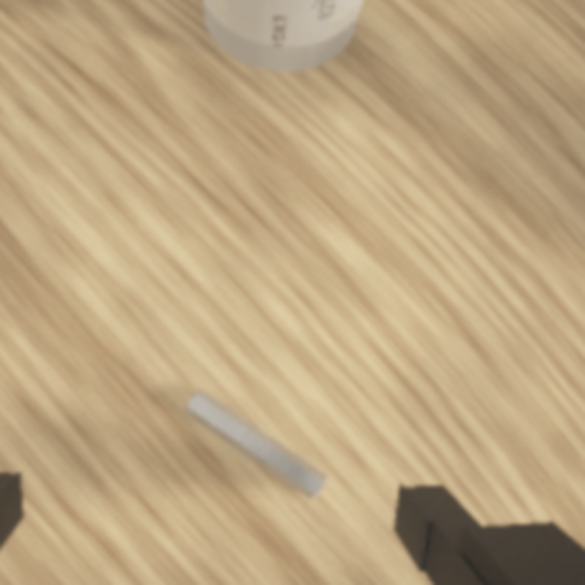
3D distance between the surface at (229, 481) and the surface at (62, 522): 52 mm
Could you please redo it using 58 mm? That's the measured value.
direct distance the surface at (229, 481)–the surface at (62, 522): 58 mm
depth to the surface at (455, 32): 233 mm
